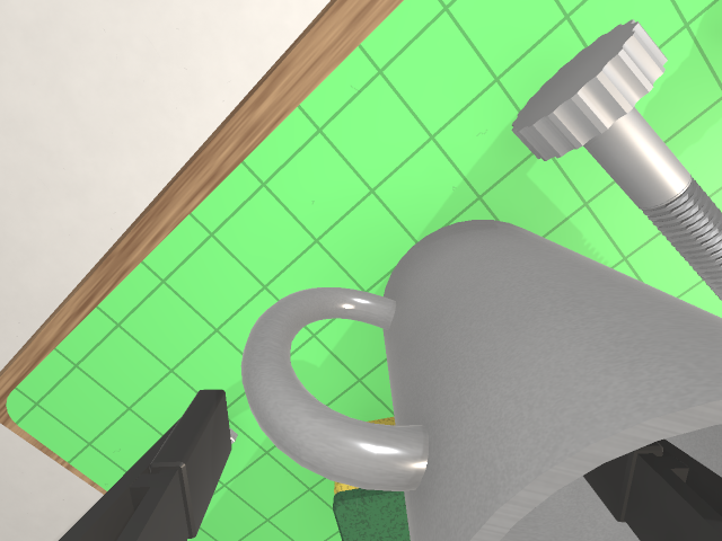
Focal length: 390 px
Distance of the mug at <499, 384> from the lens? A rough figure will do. 6 cm
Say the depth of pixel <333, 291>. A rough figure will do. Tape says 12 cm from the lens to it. 12 cm
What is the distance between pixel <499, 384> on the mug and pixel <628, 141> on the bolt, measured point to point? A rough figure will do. 10 cm
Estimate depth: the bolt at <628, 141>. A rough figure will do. 11 cm
